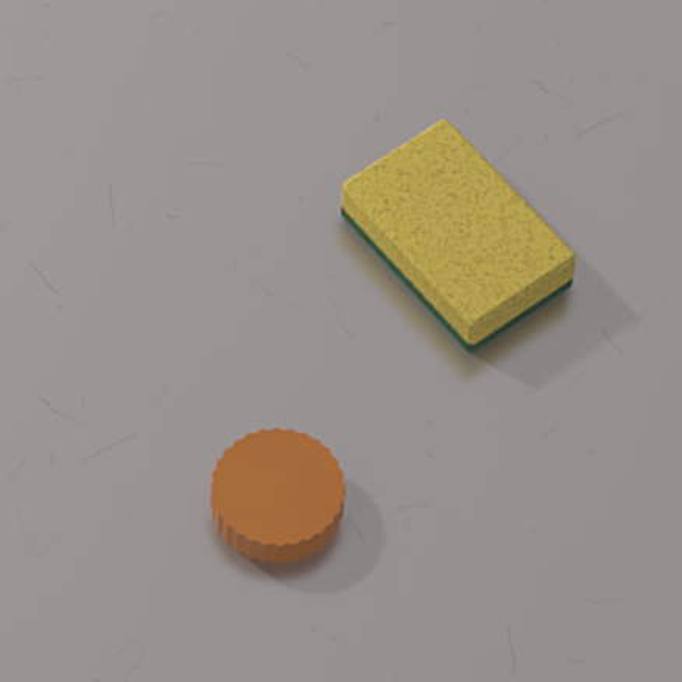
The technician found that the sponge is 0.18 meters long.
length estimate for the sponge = 0.18 meters.
